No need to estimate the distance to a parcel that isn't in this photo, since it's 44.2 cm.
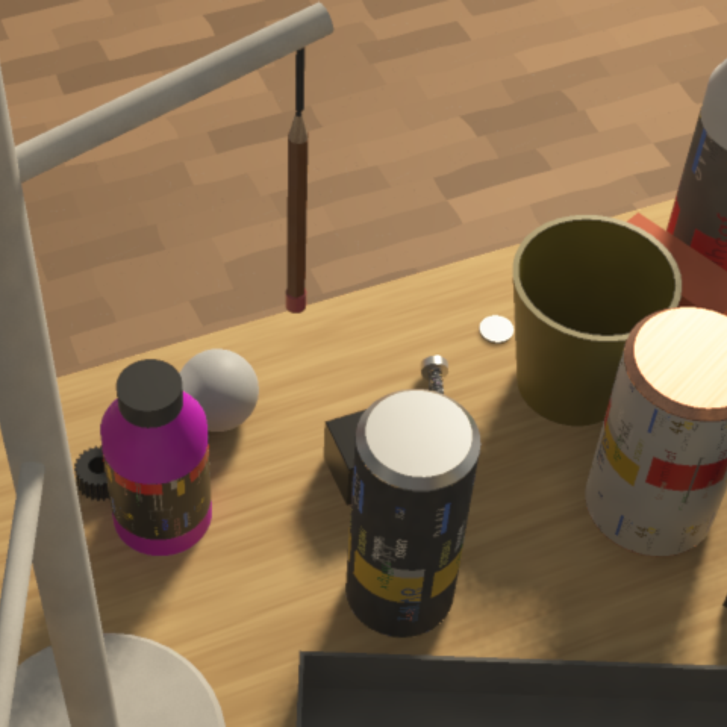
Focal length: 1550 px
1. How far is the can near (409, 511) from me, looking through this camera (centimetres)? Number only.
65.3
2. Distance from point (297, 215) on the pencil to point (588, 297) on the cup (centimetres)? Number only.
37.4
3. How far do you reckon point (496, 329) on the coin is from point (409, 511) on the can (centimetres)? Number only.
23.3
